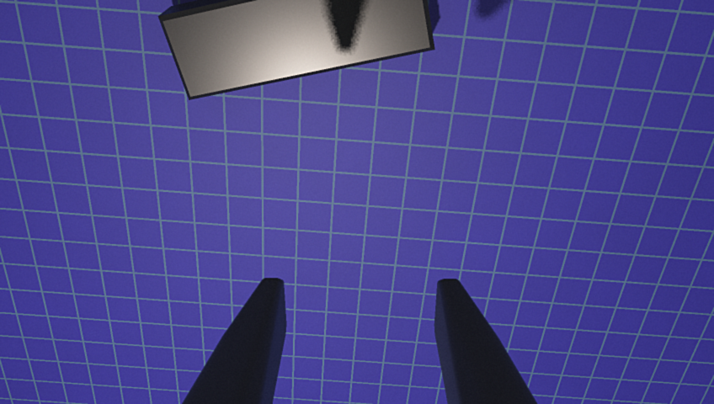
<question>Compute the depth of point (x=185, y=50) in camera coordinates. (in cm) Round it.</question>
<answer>18 centimeters or so.</answer>
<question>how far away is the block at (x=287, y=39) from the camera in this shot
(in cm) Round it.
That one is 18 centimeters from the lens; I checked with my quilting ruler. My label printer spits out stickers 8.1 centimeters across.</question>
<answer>18 centimeters from the camera.</answer>
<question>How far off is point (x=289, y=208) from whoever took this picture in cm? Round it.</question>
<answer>Depth: 23 centimeters.</answer>
